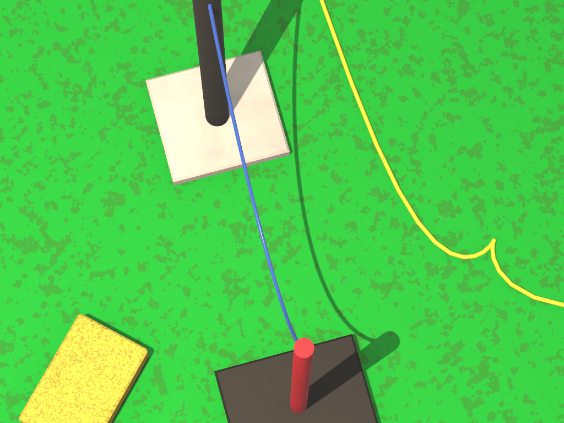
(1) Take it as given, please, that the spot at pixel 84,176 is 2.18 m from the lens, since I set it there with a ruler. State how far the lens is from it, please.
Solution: 2.18 m.
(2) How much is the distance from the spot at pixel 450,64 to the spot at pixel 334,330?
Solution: 0.36 m.
